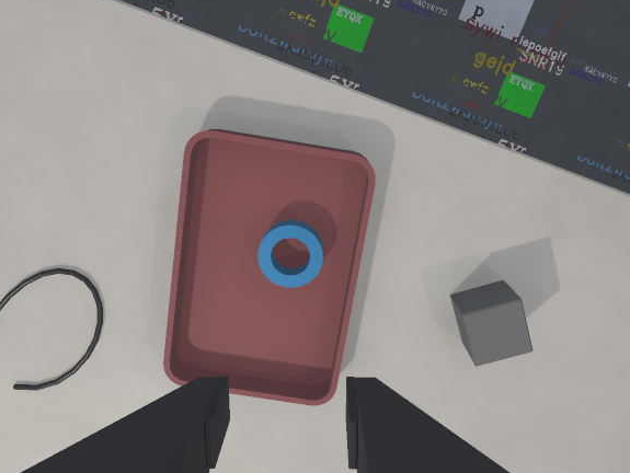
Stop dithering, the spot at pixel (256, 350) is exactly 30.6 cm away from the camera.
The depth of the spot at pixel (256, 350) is 30.6 cm.
